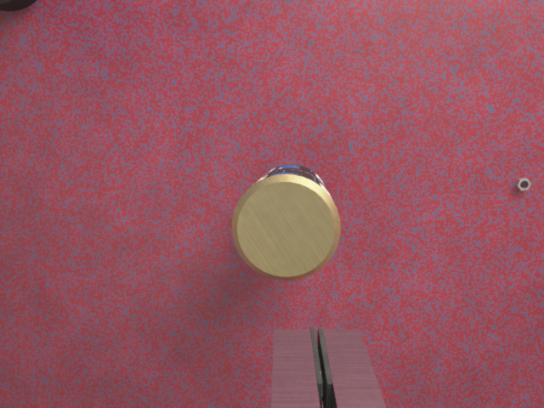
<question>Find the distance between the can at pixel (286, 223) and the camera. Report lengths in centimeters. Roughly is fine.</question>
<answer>22</answer>
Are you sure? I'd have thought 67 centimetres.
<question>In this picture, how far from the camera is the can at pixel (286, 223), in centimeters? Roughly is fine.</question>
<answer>22</answer>
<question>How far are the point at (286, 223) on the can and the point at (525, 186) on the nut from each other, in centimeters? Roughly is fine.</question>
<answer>23</answer>
